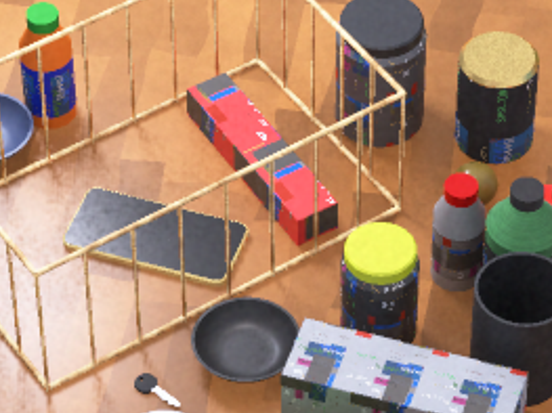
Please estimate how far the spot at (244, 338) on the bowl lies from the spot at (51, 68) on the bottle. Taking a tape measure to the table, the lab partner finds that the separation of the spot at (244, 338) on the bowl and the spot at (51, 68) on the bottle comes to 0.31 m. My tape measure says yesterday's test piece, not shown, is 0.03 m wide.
0.31 m.

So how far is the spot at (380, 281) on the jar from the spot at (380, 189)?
0.21 m.

